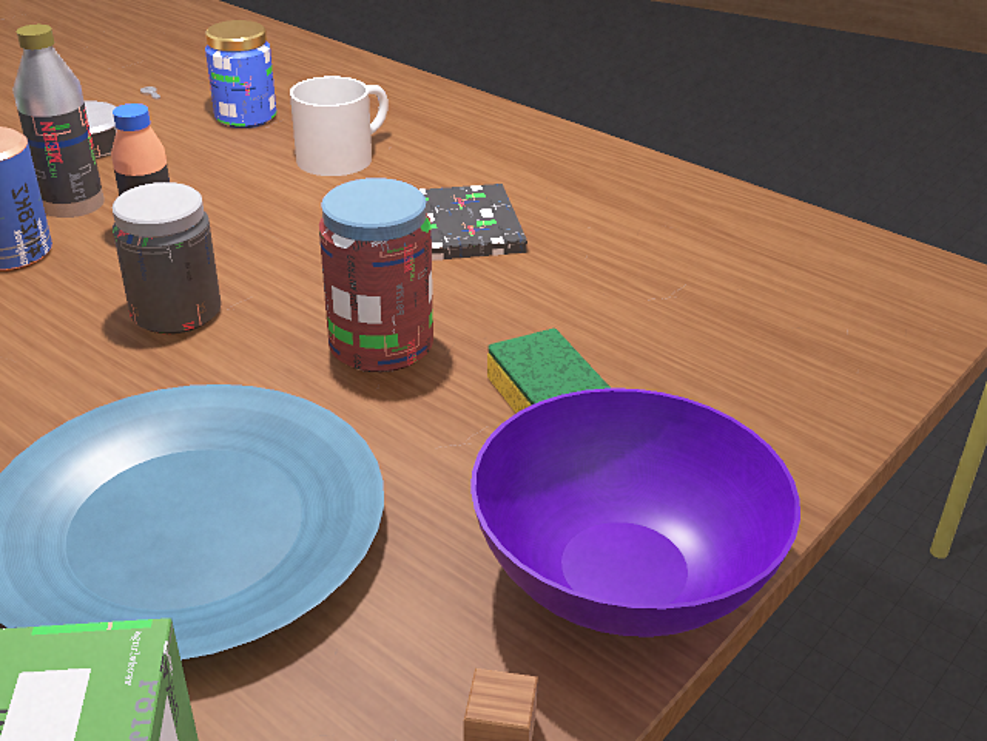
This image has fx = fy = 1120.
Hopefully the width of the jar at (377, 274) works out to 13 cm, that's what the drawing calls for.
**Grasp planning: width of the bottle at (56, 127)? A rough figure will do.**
6 cm

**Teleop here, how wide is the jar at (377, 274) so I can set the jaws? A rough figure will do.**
8 cm

